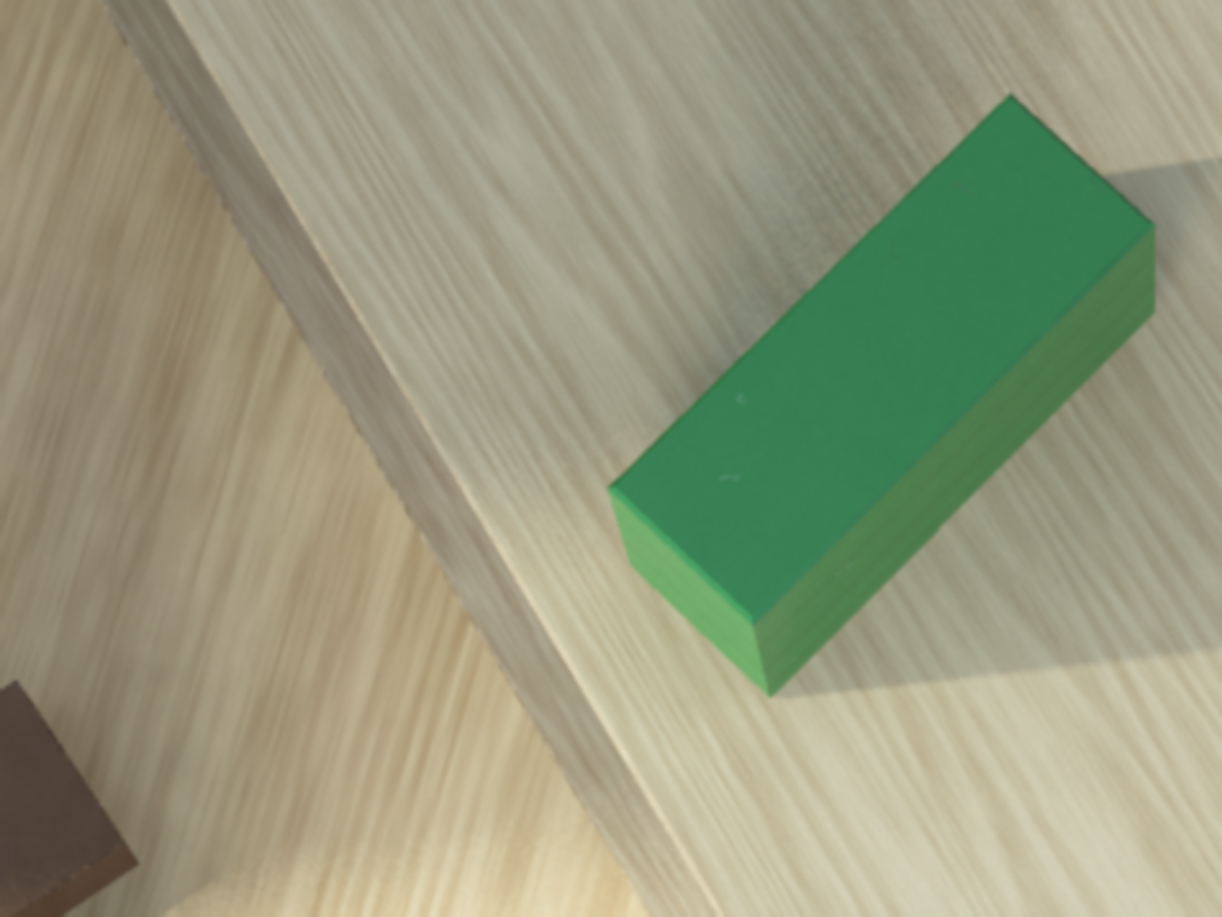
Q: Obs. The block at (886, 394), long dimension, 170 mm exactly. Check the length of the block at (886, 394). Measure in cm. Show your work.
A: Physical size ~ 17.0 cm (your figure)
No estimate is needed, so the answer is 17.0 cm.
